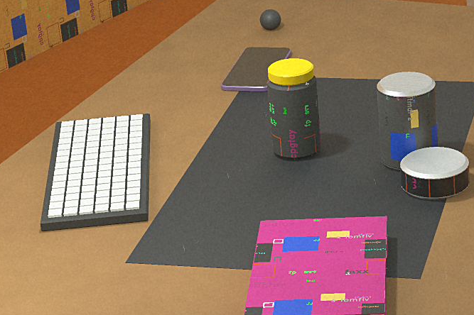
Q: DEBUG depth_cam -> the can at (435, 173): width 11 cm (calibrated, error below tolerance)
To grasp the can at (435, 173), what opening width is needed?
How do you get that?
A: Actual size = 11.0 cm, as given
There's nothing to calculate: the width is 11.0 cm.
